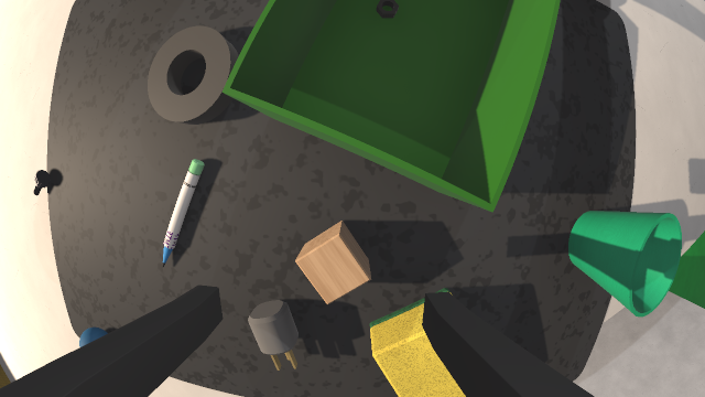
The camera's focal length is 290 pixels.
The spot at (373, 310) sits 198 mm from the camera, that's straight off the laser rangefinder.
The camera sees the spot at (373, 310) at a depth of 198 mm.
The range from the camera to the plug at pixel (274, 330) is 169 mm.
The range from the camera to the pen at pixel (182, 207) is 181 mm.
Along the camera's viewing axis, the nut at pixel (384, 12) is 163 mm out.
